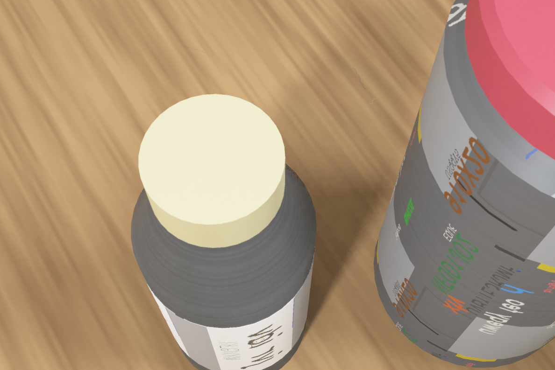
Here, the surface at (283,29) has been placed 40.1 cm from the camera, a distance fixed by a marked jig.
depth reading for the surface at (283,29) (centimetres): 40.1
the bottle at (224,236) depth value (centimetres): 19.9
